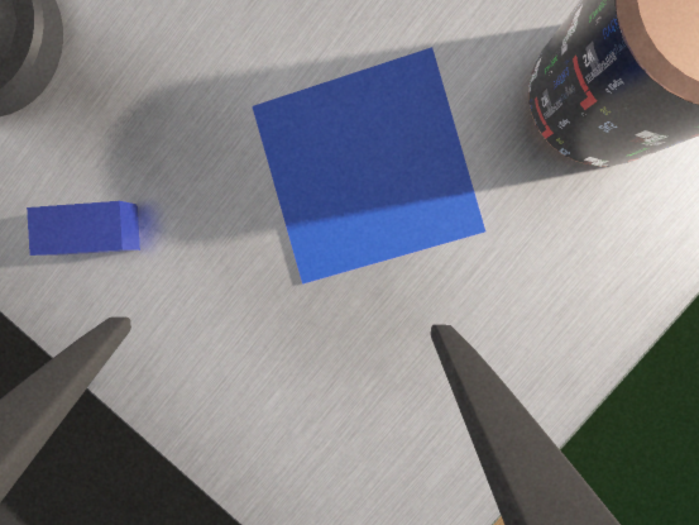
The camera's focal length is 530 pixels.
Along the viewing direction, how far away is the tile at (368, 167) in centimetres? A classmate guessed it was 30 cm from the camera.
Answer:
27 cm
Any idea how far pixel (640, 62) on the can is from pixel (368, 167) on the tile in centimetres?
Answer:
14 cm
